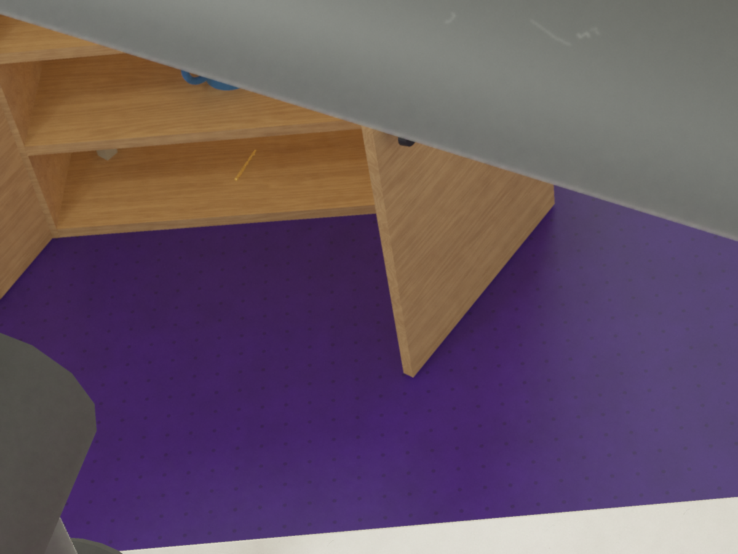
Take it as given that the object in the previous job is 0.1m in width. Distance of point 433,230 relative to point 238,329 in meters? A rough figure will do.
0.3m.
